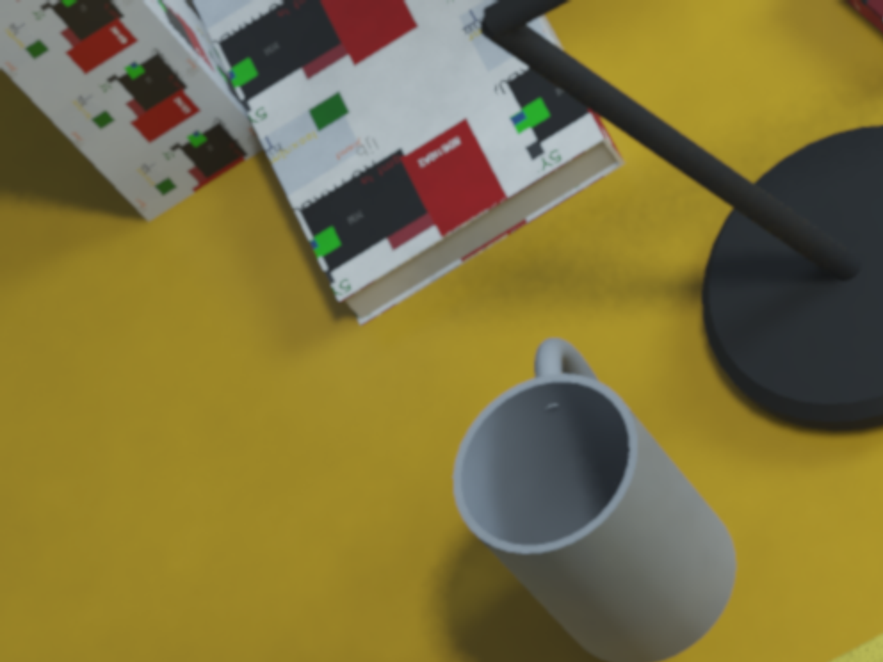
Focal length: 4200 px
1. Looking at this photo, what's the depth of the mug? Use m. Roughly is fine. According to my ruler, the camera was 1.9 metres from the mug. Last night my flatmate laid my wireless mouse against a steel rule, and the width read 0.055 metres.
1.9 metres
